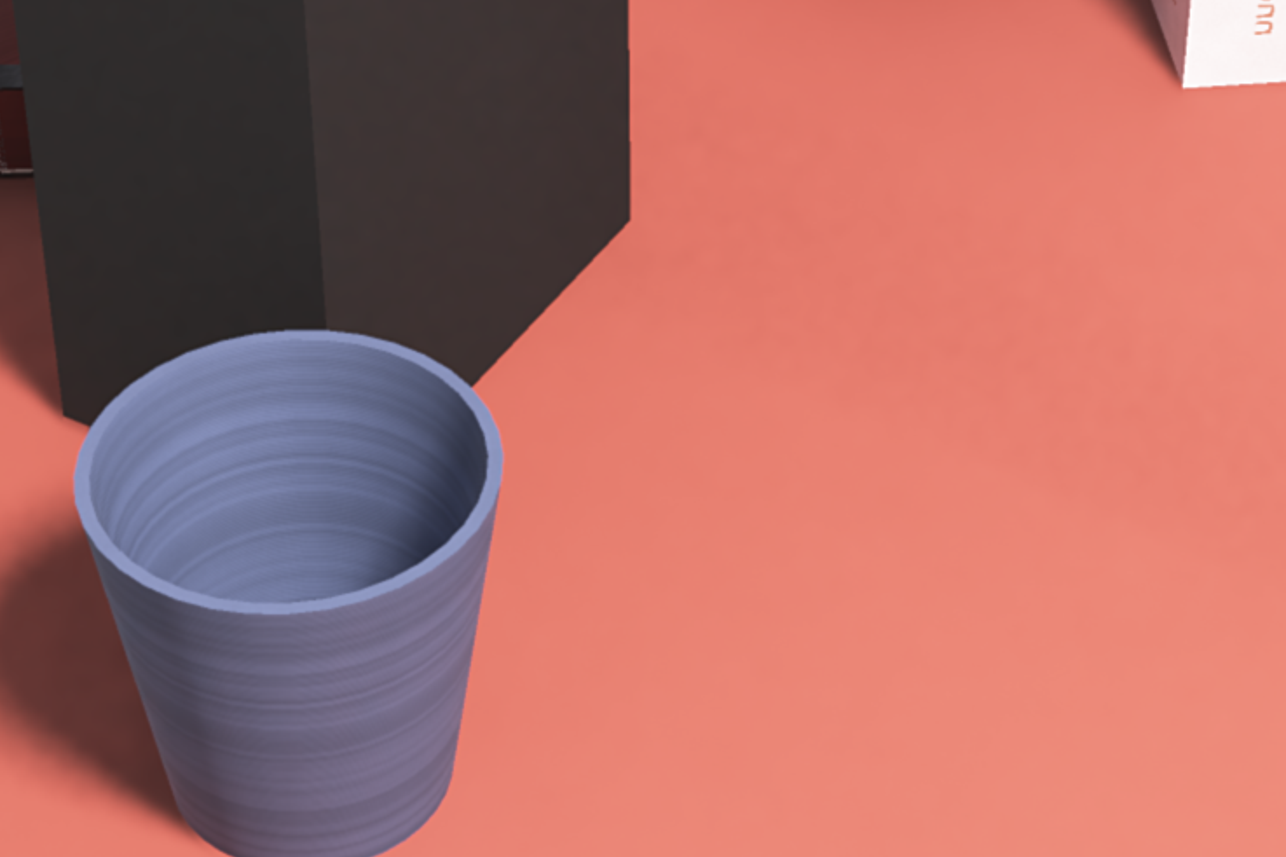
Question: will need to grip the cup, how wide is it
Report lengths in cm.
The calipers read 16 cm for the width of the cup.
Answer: 16

